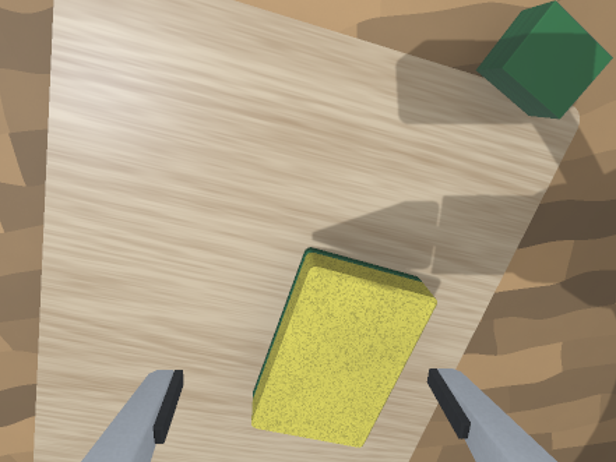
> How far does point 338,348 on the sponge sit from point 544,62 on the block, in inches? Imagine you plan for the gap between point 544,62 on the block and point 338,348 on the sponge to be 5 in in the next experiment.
6.4 in
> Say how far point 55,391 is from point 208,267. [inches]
5.1 in
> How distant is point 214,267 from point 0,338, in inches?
5.3 in
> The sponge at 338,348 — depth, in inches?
7.8 in
